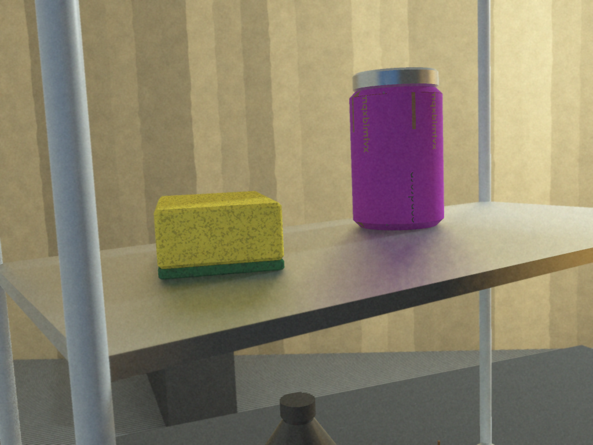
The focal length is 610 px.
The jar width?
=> 7.6 centimeters
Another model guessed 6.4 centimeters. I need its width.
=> 7.6 centimeters
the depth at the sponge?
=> 34.9 centimeters
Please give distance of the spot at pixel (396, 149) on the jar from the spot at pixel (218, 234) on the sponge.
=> 19.9 centimeters
